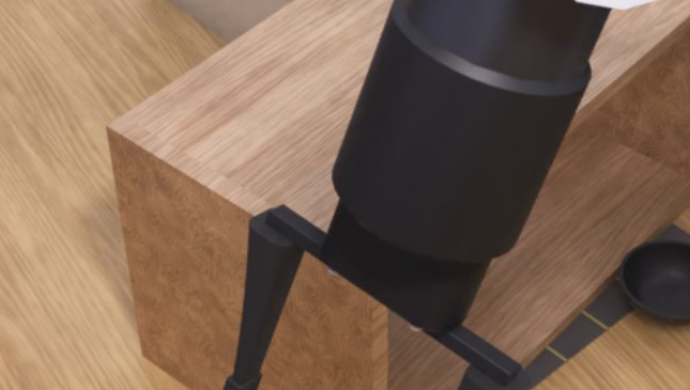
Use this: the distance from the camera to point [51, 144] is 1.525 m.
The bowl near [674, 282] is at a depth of 1.363 m.
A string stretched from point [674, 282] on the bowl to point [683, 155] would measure 0.142 m.
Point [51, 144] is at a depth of 1.525 m.
